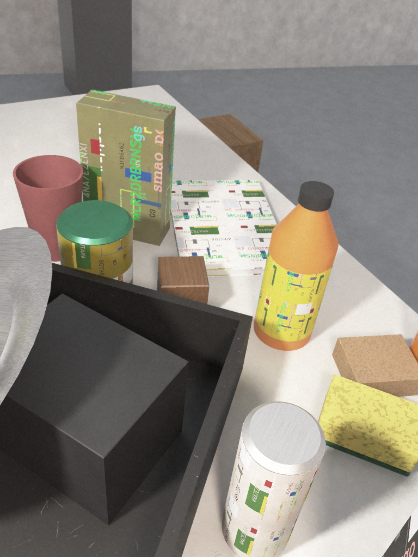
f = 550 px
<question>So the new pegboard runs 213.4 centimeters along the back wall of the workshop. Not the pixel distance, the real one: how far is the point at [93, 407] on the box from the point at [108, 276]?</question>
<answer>Roughly 18.4 centimeters.</answer>
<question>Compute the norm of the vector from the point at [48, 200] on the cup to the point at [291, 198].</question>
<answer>Roughly 163 centimeters.</answer>
